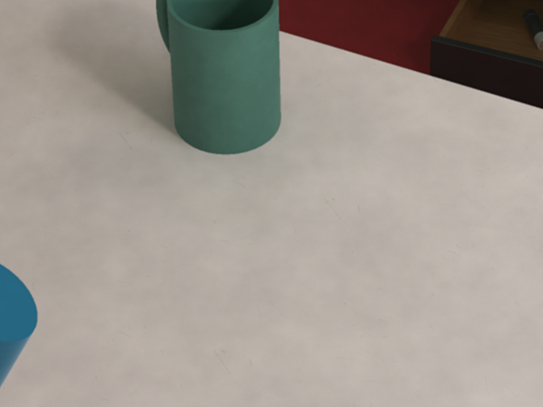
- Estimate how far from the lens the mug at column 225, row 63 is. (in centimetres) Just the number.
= 161
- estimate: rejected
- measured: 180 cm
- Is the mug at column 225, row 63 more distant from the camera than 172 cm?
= Yes
